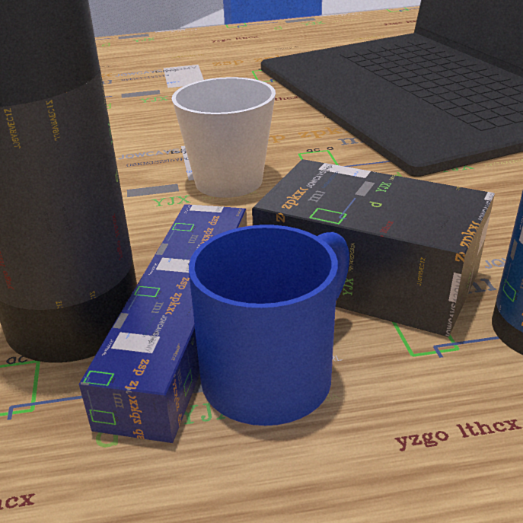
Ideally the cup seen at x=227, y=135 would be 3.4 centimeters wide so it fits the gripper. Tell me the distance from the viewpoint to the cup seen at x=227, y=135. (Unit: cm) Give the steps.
True span ≈ 6.8 cm
Edge pixels: (183, 137), (268, 137)
Apparent span = 268 - 183 = 85 px
Focal length ≈ 660 px
Distance = focal length · true span / apparent span = 660 · 6.8 / 85 = 52.8 cm
